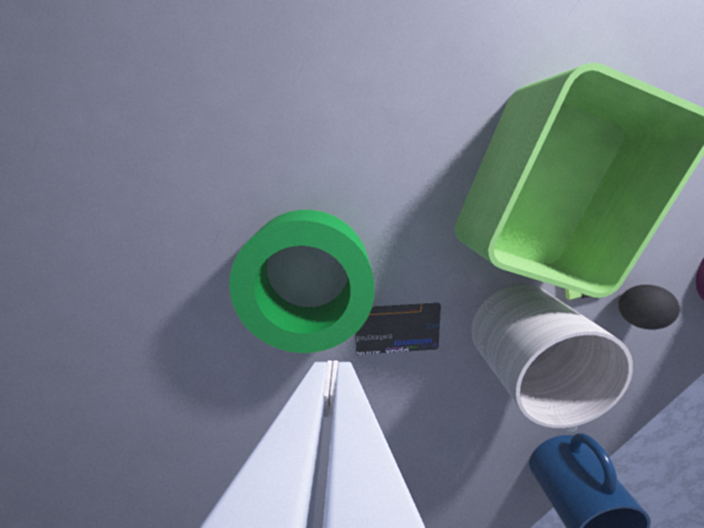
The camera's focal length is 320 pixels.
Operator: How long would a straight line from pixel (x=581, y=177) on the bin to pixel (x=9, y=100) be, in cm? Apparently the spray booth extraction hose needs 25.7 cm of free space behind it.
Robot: 46.5 centimetres
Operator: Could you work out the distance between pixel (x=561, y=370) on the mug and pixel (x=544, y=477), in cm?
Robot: 15.7 centimetres
